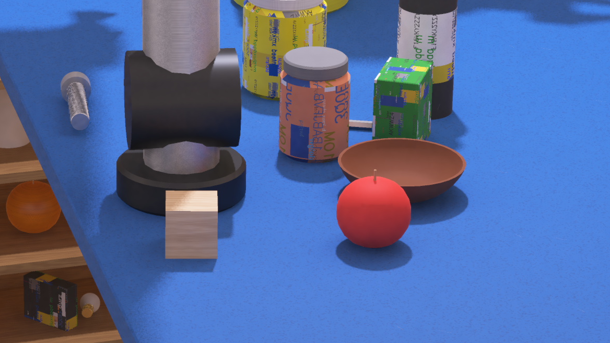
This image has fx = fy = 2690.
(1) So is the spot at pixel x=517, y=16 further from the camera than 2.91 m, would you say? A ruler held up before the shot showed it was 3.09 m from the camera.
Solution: Yes
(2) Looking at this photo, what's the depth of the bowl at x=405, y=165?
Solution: About 2.63 m
